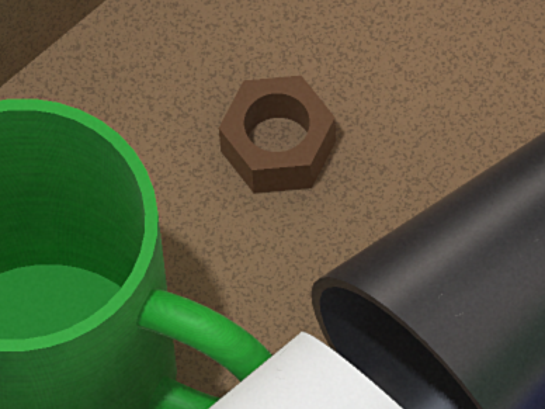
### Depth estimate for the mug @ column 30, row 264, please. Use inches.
I'd say 47.4 inches.

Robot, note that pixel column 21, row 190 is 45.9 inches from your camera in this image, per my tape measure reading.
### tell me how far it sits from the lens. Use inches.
The depth is 45.9 inches.

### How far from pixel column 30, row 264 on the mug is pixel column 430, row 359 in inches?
Straight line: 4.1 inches.

